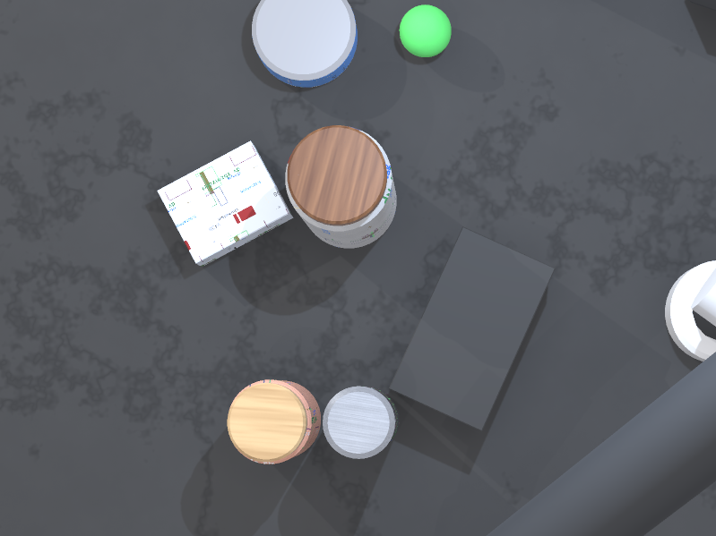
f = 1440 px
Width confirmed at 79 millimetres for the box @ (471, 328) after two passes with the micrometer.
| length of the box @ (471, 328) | 139 millimetres |
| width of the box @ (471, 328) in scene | 79 millimetres |
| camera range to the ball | 1167 millimetres |
